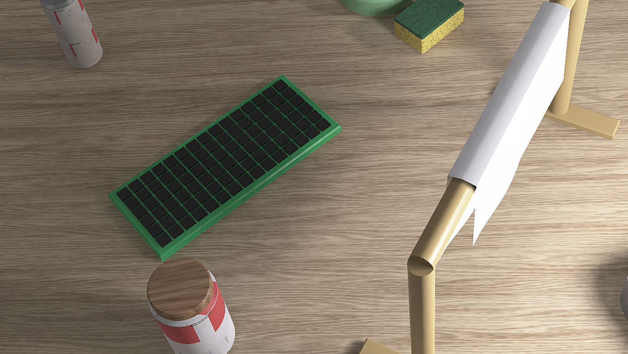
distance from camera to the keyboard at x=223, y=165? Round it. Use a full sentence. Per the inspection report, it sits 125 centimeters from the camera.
Seen from the camera, the keyboard at x=223, y=165 lies at a depth of 125 centimeters.
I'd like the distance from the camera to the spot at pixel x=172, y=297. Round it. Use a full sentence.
Relative to the camera, the spot at pixel x=172, y=297 sits at a depth of 101 centimeters.
